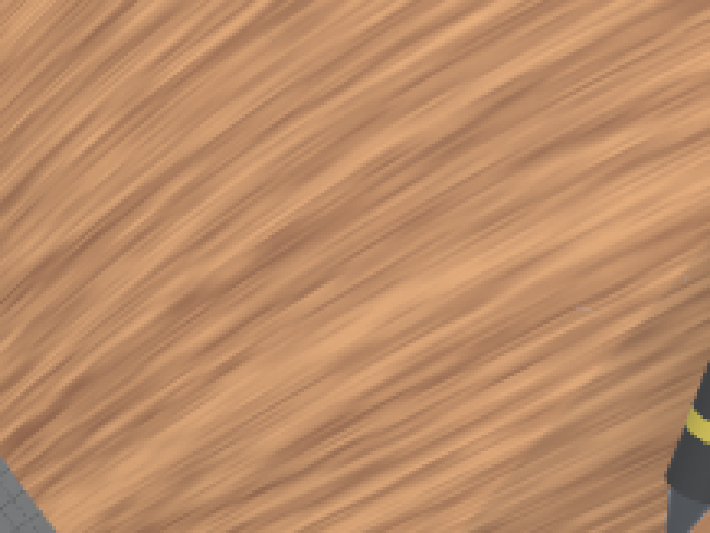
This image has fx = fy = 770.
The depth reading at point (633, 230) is 17.3 centimetres.
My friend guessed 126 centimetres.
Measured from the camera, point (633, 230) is 17.3 centimetres away.
